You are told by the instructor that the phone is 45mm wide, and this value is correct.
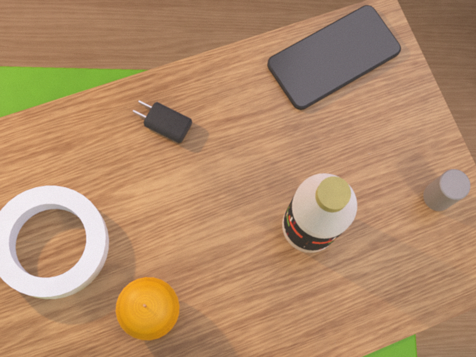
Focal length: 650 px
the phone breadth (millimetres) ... 45
